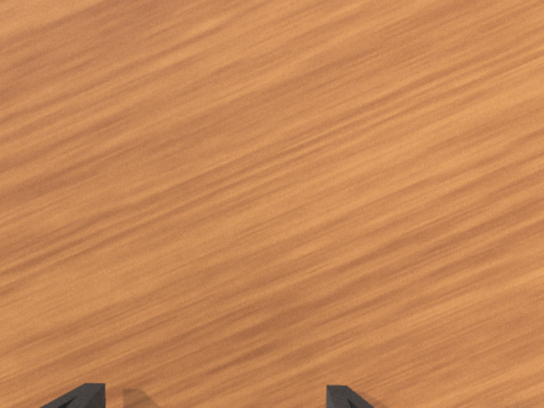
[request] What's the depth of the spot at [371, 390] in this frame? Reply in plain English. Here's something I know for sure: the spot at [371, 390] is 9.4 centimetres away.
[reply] The camera sees the spot at [371, 390] at a depth of 9.4 centimetres.
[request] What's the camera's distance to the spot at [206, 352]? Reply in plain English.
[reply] The spot at [206, 352] sits 9.2 centimetres from the camera.
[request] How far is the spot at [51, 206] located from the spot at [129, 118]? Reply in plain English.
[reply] Between the spot at [51, 206] and the spot at [129, 118], the distance is 2 centimetres.
